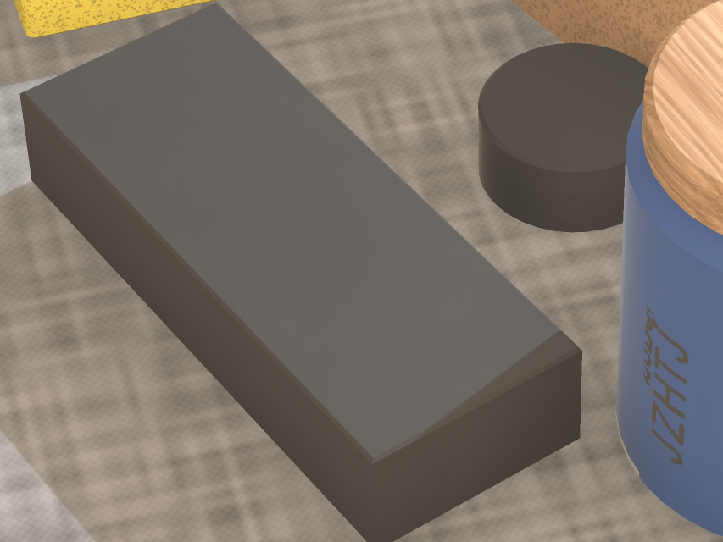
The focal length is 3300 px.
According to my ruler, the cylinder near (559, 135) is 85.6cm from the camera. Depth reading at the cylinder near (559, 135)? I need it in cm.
85.6cm.
